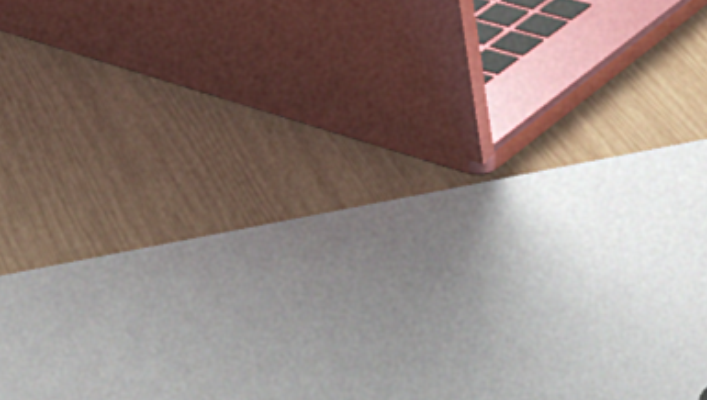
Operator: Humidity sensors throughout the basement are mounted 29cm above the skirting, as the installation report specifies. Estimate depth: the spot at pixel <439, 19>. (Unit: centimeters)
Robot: 104.9 centimeters
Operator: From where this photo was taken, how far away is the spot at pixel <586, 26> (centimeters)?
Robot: 117.5 centimeters
